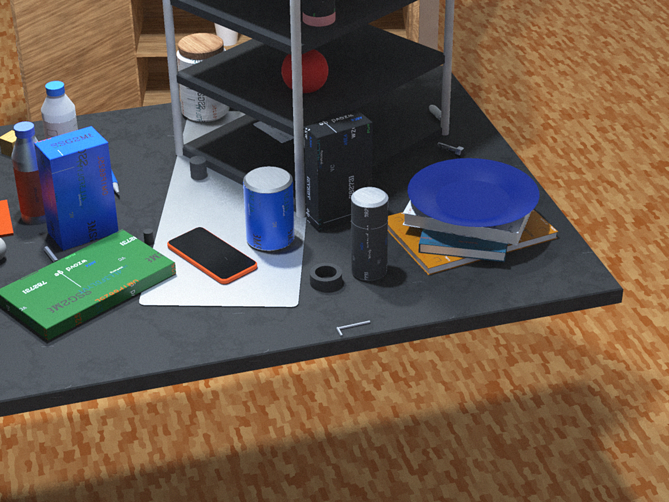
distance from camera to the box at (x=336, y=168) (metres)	2.04
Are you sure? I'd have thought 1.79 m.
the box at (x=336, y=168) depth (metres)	2.04
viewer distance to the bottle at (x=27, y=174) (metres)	2.07
